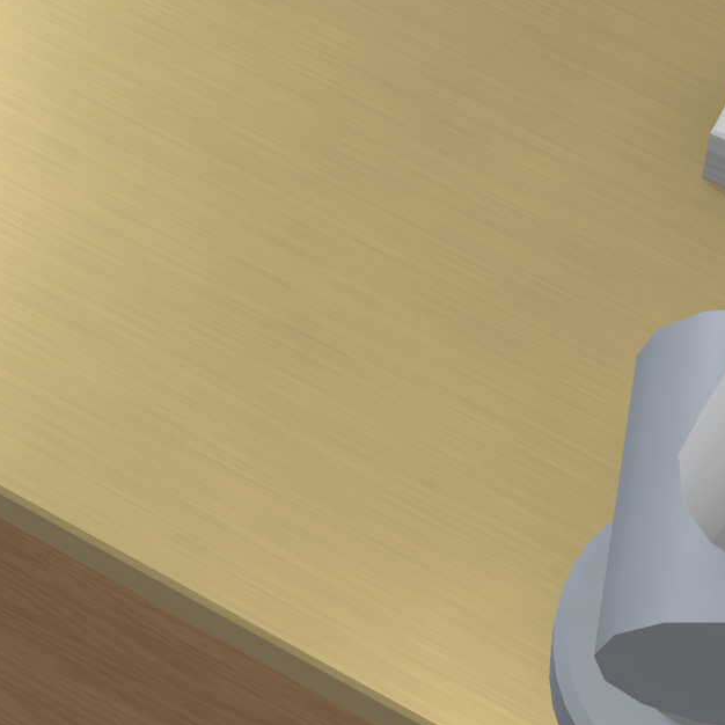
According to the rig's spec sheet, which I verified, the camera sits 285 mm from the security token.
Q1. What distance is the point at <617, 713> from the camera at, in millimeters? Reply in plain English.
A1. Measured from the camera, the point at <617, 713> is 745 mm away.

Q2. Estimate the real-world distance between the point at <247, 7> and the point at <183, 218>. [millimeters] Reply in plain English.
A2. Taking depth into account, the point at <247, 7> and the point at <183, 218> are 87 mm apart.

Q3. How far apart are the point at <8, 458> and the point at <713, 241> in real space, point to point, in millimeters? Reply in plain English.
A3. The vector from the point at <8, 458> to the point at <713, 241> has a length of 243 mm.

